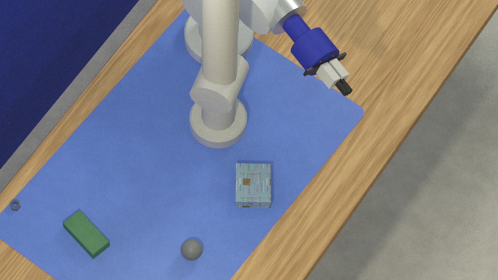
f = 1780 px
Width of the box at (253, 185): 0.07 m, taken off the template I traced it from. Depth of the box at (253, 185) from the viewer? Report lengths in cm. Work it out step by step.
Actual size = 7.0 cm (your figure)
Opposite edges: (235, 185), (270, 185)
Size in pixels = 270 - 235 = 35 px
Depth = focal length · actual size / size in pixels = 1780 · 7.0 / 35 = 356.0 cm
